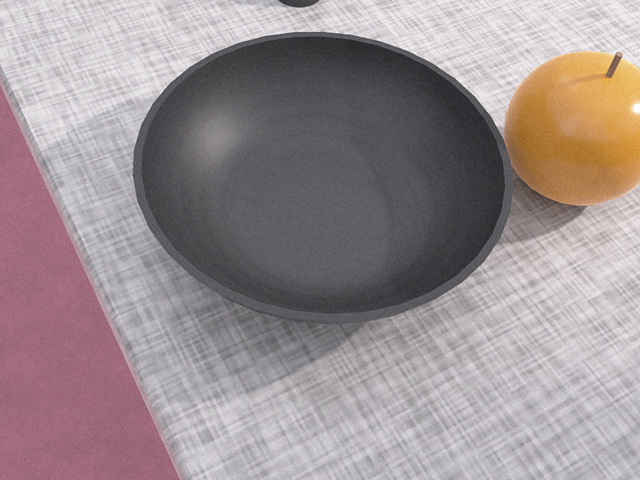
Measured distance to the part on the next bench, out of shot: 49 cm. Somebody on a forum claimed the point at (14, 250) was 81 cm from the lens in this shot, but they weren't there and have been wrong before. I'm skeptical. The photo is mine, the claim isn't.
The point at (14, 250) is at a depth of 112 cm.
